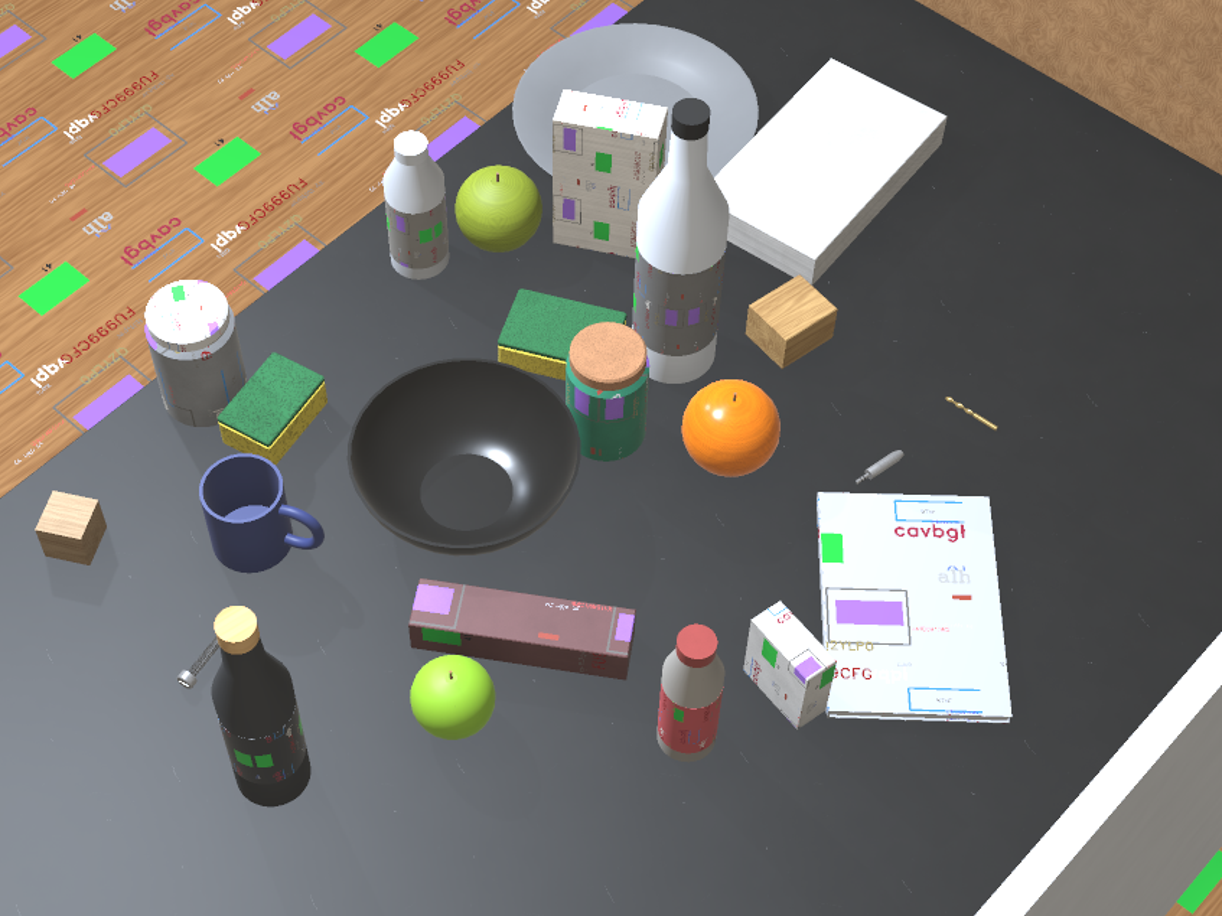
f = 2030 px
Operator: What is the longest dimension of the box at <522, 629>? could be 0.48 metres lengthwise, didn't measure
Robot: 0.18 metres
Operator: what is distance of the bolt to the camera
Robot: 1.66 metres
